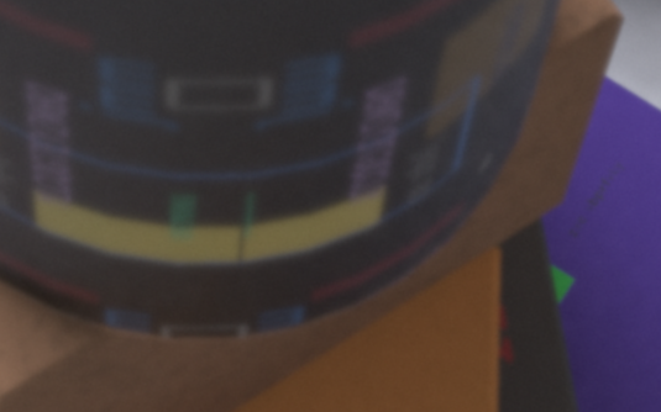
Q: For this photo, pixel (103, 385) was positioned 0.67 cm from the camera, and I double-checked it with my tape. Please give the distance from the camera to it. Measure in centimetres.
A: That 0.67 cm doesn't fit this picture. I'd estimate 40.8 cm.
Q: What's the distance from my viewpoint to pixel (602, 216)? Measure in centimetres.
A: 59.3 cm
